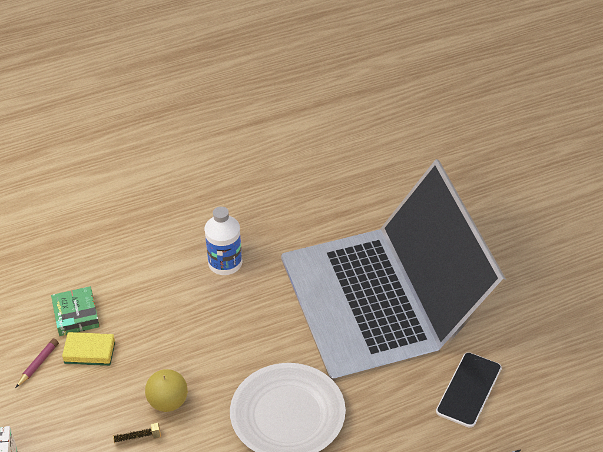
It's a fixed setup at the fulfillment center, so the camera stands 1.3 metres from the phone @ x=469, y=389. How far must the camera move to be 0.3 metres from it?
1 metre
